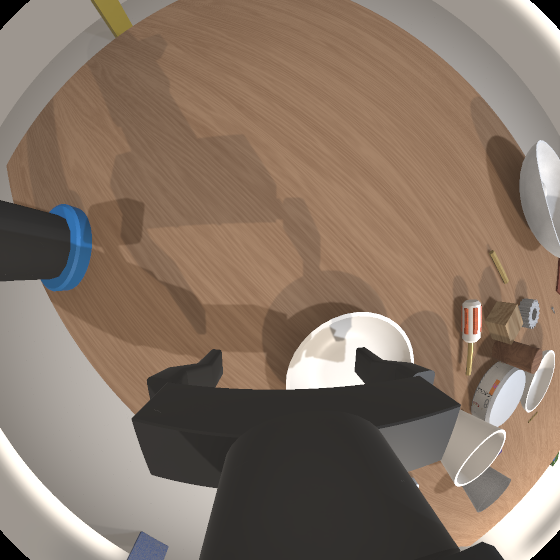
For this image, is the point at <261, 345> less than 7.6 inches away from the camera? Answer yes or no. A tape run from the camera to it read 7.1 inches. Yes.
